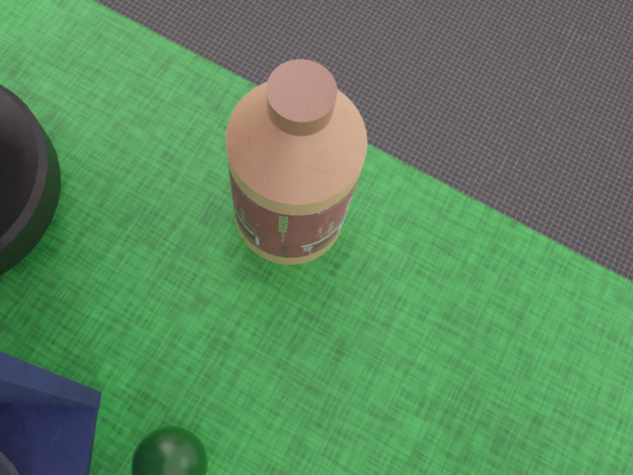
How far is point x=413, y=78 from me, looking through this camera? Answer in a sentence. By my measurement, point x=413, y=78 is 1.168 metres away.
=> Point x=413, y=78 sits 1.168 metres from the camera.
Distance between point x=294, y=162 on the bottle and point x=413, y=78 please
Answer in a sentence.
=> The direct distance between point x=294, y=162 on the bottle and point x=413, y=78 works out to 0.919 metres.
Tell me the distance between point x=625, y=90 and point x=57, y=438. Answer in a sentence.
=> The 3D distance between point x=625, y=90 and point x=57, y=438 comes to 1.137 metres.
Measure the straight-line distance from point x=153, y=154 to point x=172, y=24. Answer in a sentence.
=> Going straight from point x=153, y=154 to point x=172, y=24 covers 0.819 metres.
